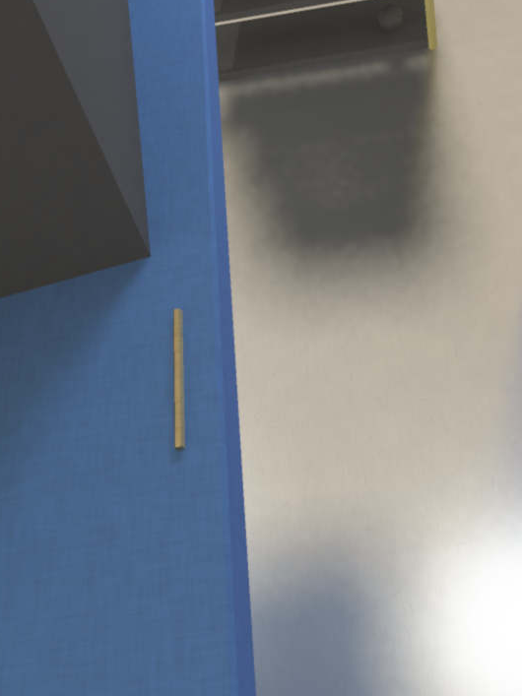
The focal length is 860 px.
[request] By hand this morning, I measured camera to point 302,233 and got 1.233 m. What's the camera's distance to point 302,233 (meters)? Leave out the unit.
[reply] 1.233
